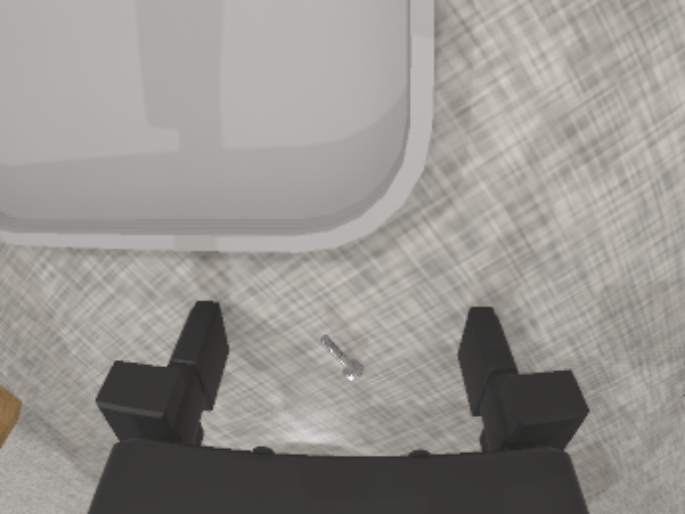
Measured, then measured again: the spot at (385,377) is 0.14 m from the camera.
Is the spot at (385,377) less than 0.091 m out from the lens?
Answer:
nope
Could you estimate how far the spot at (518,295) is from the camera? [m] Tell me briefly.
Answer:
It's 0.118 m away.
